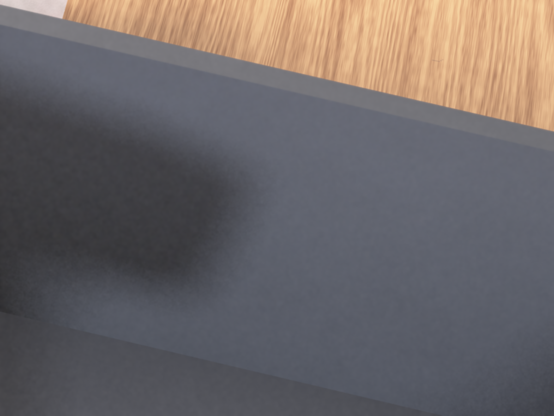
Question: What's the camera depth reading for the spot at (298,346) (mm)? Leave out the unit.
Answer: 688

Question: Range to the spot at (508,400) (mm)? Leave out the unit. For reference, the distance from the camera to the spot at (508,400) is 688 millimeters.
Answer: 688

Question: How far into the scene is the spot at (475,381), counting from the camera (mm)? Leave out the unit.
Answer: 682

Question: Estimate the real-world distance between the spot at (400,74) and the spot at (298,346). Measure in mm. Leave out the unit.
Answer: 176

